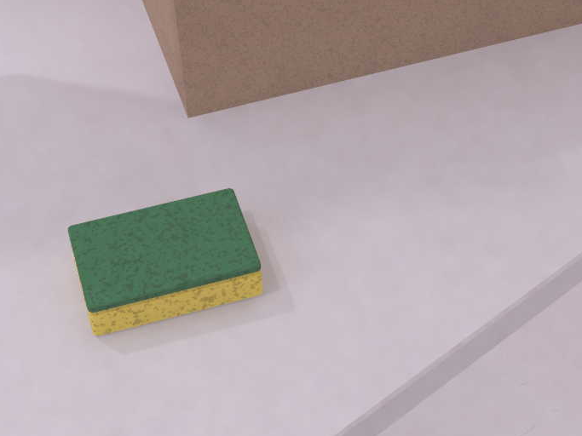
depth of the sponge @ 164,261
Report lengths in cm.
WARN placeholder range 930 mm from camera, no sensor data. ~83 centimeters
